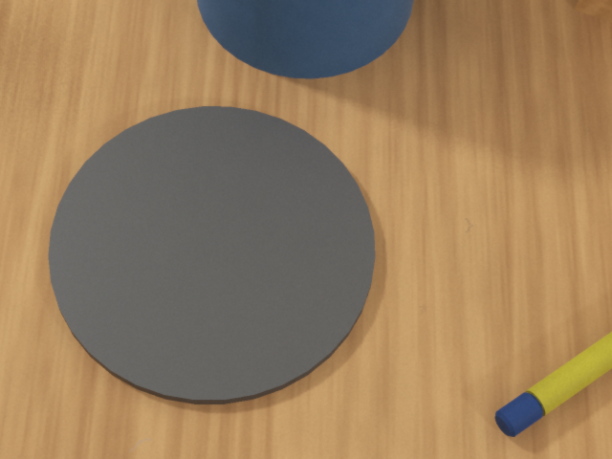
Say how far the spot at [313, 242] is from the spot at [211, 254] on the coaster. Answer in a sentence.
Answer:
As the crow flies, the spot at [211, 254] on the coaster to the spot at [313, 242] is 0.031 meters.
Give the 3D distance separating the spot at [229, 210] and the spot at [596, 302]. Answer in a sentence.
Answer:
The Euclidean distance from the spot at [229, 210] to the spot at [596, 302] measures 0.114 meters.
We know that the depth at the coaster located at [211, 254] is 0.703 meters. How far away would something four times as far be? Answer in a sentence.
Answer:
It works out to 2.812 meters.
